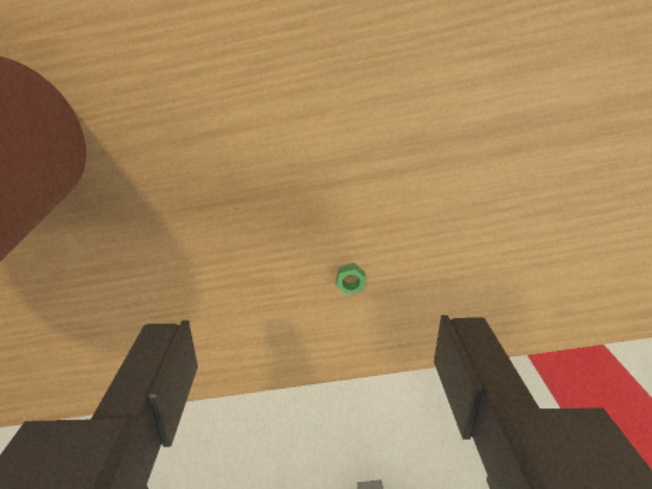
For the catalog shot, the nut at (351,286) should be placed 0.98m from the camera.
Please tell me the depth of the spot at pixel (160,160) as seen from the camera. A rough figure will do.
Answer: ~0.18m.
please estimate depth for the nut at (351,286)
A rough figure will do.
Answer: ~0.2m.
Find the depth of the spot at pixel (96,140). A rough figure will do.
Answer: ~0.17m.
